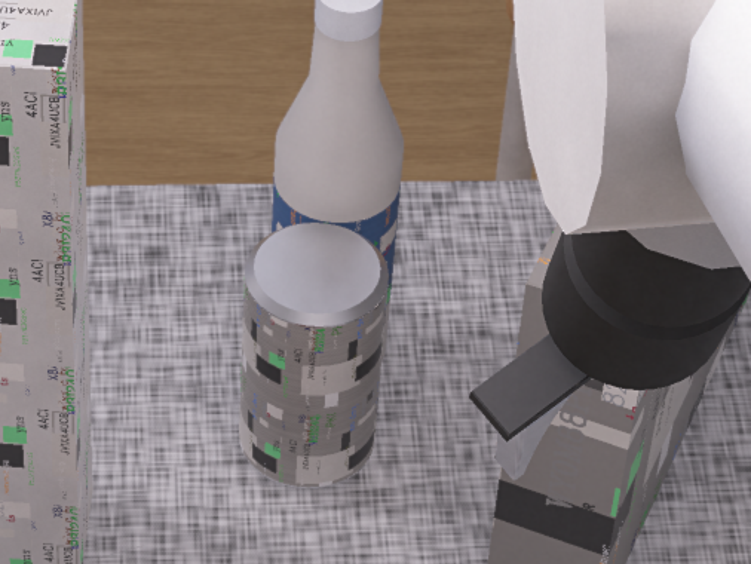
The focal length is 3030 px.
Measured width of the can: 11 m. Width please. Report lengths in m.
About 0.06 m, going by the photo. Is 11 m a typo?
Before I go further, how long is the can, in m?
0.13 m.
